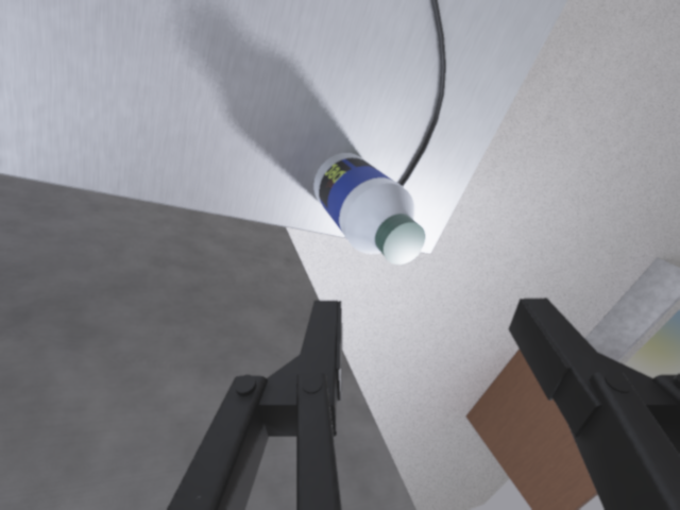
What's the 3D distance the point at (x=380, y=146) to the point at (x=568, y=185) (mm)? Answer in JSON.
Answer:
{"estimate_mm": 1813}
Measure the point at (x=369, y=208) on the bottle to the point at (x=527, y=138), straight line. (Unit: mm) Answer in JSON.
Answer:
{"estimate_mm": 1515}
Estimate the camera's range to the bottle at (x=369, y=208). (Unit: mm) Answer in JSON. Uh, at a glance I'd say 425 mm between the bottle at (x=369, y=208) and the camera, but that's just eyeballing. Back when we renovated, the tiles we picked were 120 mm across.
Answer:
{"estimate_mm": 206}
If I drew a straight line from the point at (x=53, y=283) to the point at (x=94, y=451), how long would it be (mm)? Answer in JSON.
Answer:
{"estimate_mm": 270}
